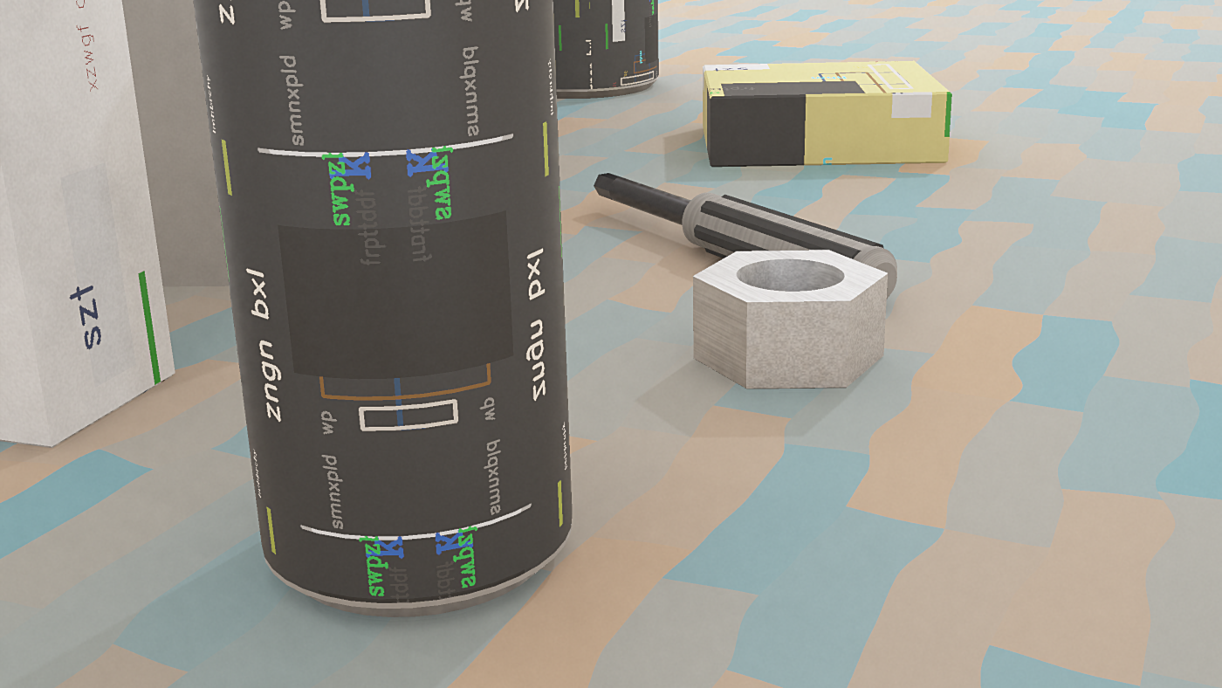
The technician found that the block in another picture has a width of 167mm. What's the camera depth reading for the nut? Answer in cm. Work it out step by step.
Real span ≈ 4.4 cm
Endpoints: (693, 320), (885, 318)
Apparent span = √((885 − 693)² + (320 − 318)²) = 192 px
Focal length ≈ 1380 px
Depth = focal length × real span ÷ apparent span = 1380 × 4.4 ÷ 192 = 31.6 cm
